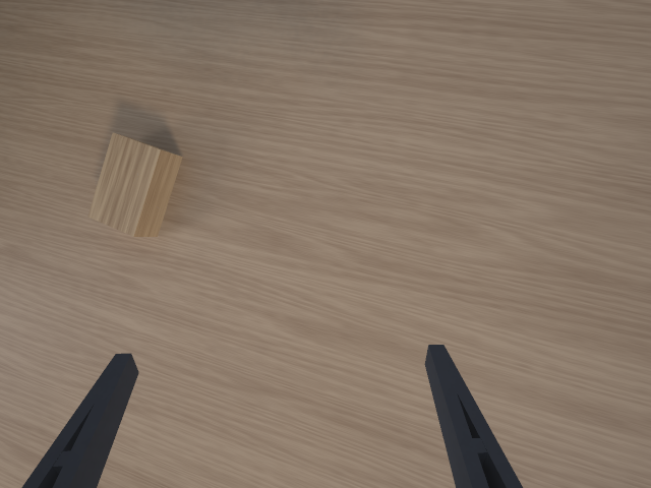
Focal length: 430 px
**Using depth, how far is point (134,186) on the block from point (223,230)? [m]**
0.05 m

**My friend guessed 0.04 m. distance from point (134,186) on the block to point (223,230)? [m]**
0.05 m

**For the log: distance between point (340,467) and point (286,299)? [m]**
0.09 m

